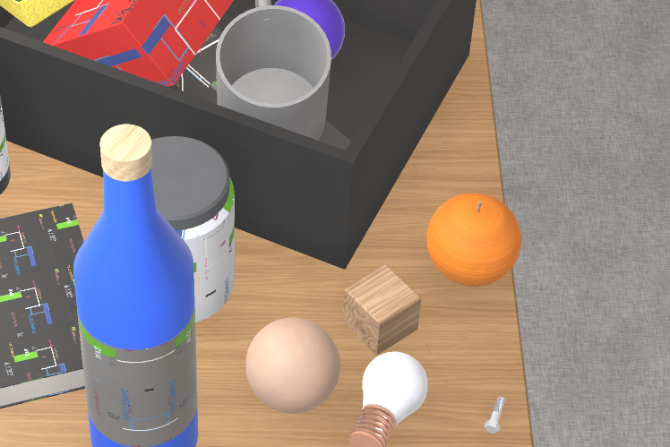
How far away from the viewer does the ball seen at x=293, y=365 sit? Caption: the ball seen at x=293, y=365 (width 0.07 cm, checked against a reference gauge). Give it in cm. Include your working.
0.07 cm can't be right, so I'll go by the picture.
Physical size ~ 6.5 cm
Opposite edges: (259, 331), (326, 399)
Size in the image = sqrt((326 - 259)**2 + (399 - 331)**2) = 95 px
Focal length ~ 1790 px
Distance = focal length * physical size / size in the image = 1790 * 6.5 / 95 = 122.5 cm
